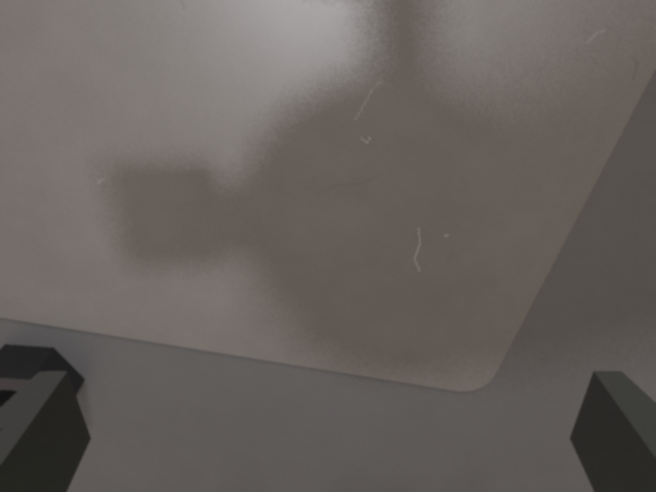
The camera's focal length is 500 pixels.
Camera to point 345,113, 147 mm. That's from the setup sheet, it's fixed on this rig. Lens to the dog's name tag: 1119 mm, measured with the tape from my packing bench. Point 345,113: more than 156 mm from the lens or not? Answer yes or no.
No
